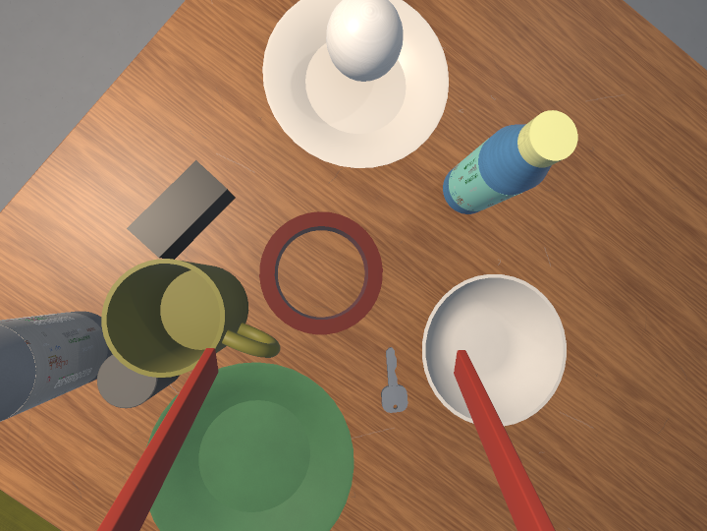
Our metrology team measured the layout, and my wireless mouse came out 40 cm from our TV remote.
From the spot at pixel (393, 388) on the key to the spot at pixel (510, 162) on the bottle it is 20.4 cm.
